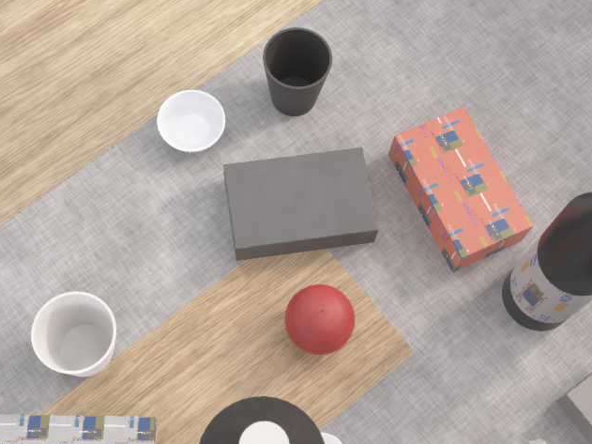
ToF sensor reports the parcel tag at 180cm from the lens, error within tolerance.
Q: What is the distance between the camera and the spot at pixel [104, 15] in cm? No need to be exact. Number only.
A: 217
